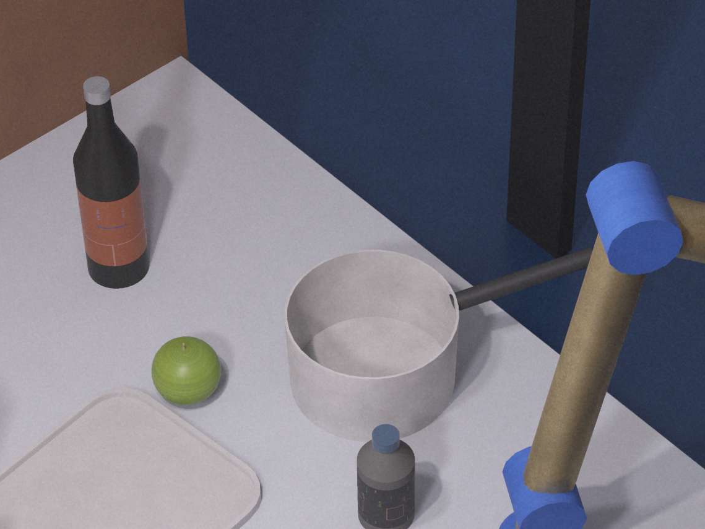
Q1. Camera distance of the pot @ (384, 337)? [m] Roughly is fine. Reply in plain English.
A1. Somewhere near 2.8 meters.

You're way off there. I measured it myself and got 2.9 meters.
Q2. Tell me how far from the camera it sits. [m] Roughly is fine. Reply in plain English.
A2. It's 2.9 meters.

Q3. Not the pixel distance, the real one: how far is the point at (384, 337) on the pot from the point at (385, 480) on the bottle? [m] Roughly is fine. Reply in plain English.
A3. Straight line: 0.3 meters.

